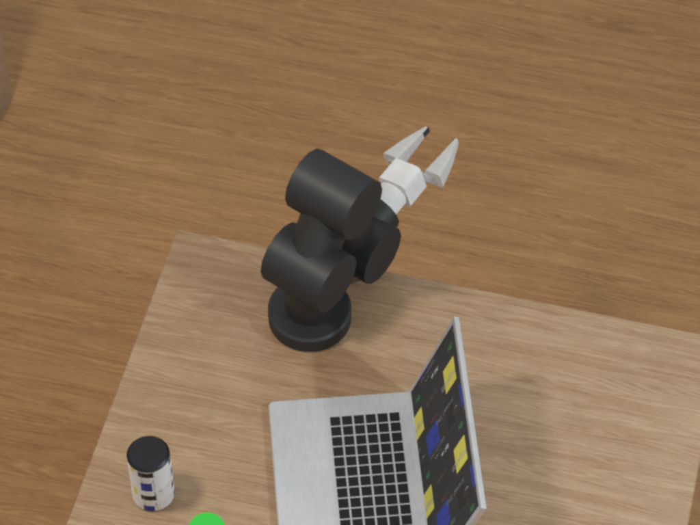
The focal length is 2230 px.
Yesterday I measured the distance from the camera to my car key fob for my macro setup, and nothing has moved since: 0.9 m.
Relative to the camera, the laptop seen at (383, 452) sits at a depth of 3.52 m.
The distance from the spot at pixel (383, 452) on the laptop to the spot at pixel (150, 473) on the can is 0.38 m.
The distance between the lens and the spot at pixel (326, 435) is 3.54 m.
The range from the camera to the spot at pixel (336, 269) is 3.53 m.
